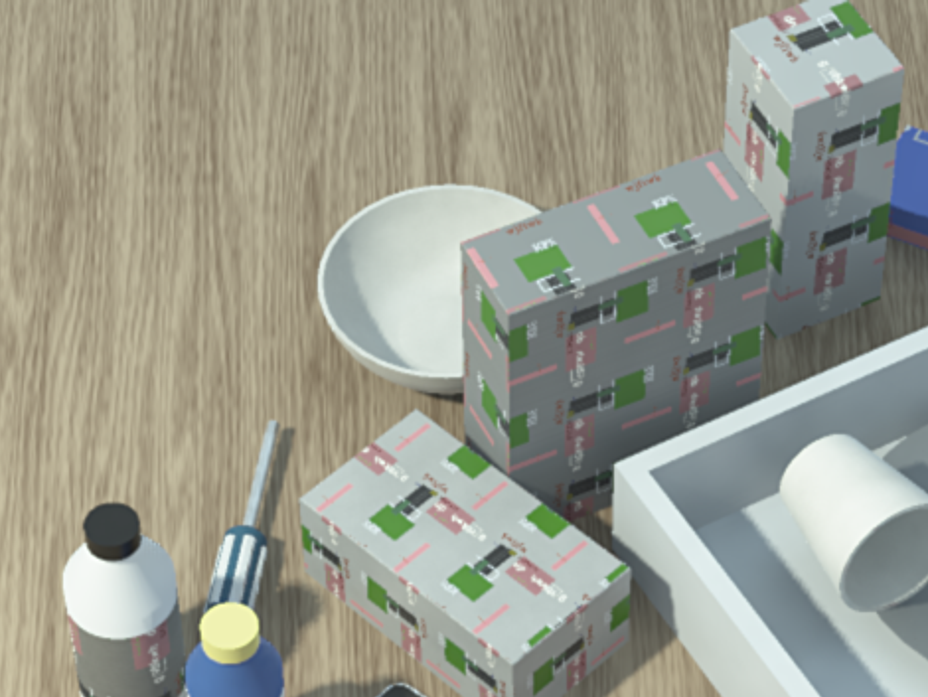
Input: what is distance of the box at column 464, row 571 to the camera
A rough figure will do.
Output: Roughly 205 cm
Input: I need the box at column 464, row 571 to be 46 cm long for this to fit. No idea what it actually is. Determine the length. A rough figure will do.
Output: Roughly 18 cm
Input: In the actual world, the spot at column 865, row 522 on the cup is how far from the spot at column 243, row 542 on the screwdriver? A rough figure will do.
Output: Roughly 35 cm
